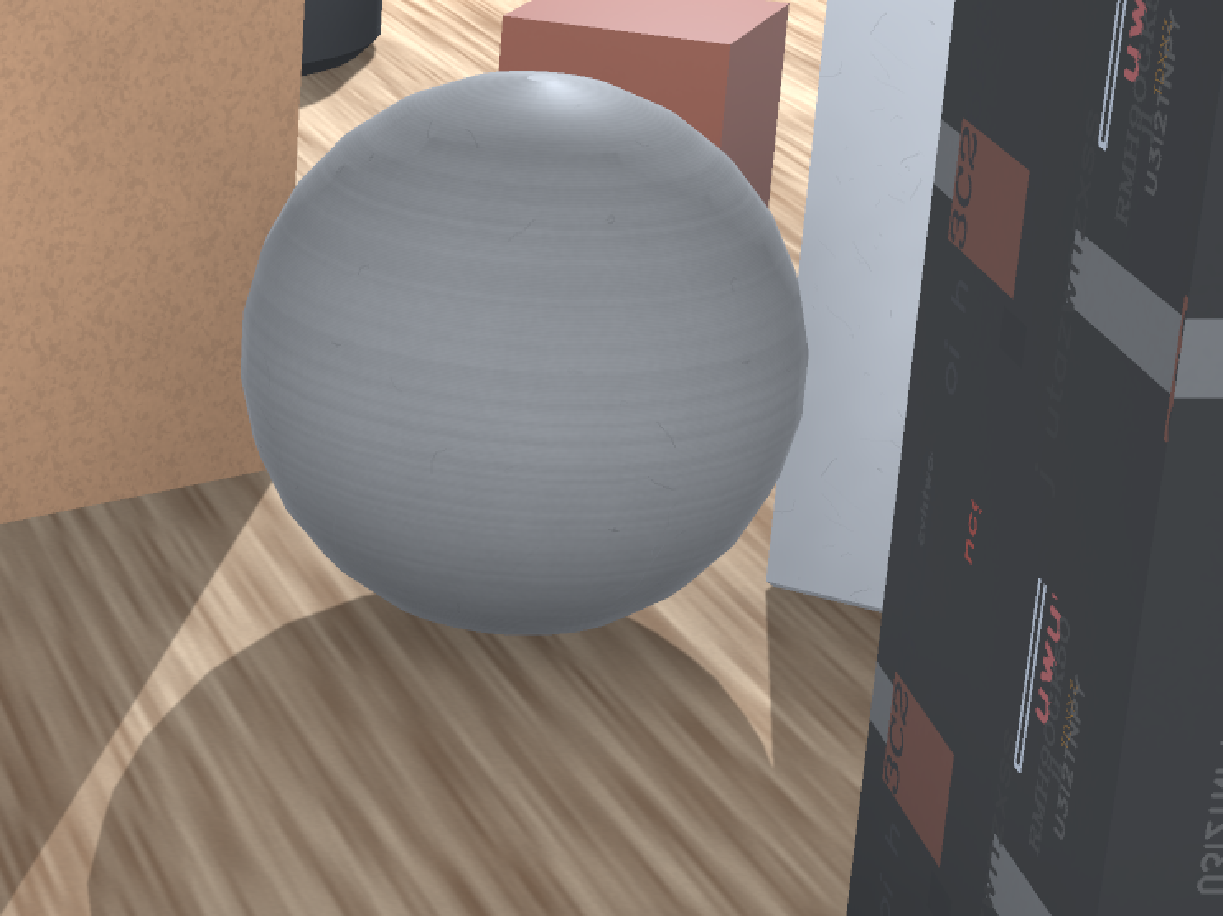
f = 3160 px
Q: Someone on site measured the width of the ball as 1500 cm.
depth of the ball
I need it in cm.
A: 34.1 cm
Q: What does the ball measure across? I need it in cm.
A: That 1500 cm doesn't fit this picture. I'd estimate 6.4 cm.
